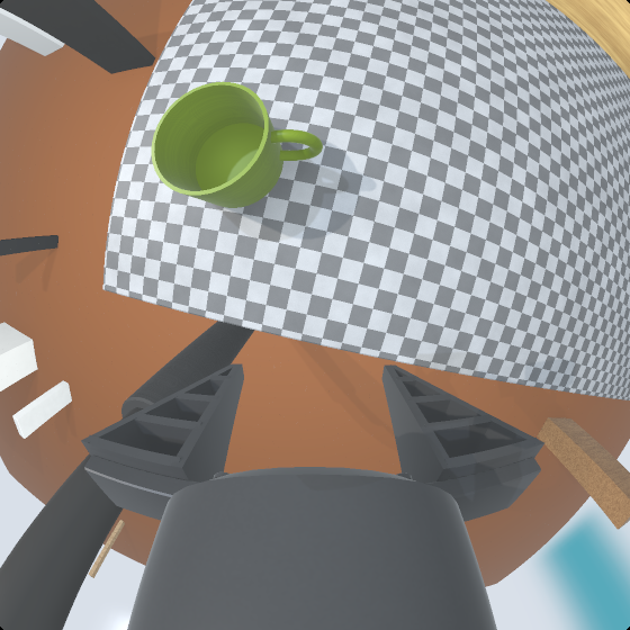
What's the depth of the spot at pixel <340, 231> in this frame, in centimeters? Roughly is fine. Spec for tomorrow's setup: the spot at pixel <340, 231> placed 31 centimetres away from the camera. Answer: The depth is 25 centimetres.
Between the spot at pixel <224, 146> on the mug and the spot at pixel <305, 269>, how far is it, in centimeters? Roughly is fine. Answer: About 15 centimetres, straight-line.
